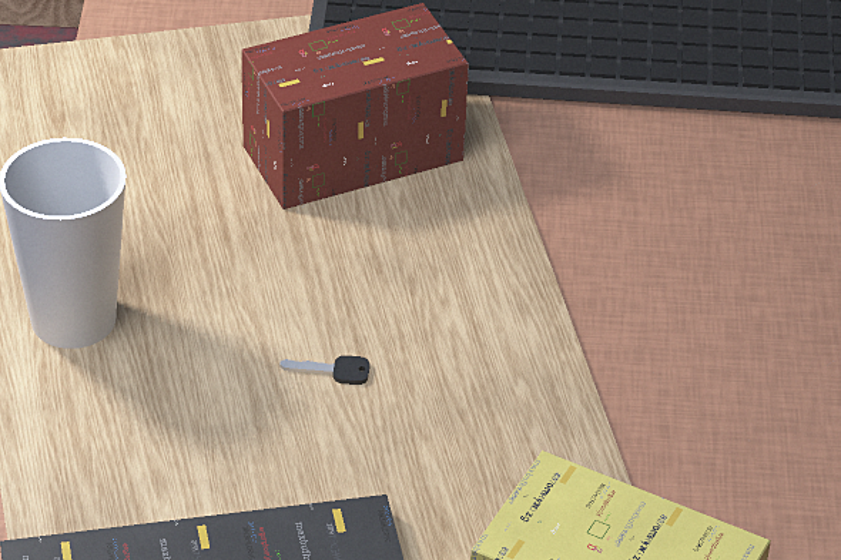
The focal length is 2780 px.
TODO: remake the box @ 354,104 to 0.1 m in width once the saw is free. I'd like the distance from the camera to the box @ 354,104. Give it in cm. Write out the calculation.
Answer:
Real size: about 9.8 cm
Edges: (335, 26), (376, 184)
Size in pixels = sqrt((376 - 335)^2 + (184 - 26)^2) = 163 px
Distance from the camera = focal length * real size / size in pixels = 2780 * 9.8 / 163 = 167.1 cm
